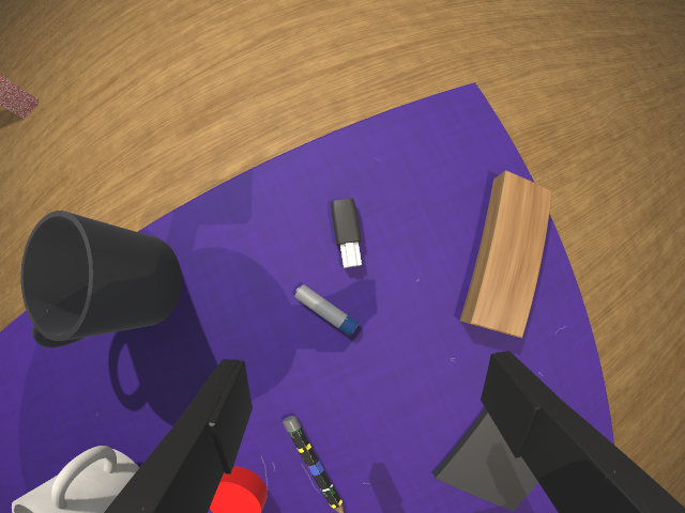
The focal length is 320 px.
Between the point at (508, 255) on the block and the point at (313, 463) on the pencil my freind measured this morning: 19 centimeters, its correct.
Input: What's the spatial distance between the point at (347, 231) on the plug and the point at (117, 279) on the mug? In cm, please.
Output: ~13.7 centimeters
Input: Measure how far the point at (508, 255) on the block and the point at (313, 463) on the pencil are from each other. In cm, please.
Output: 19 centimeters
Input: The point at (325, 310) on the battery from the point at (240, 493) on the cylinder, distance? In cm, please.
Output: ~14.6 centimeters
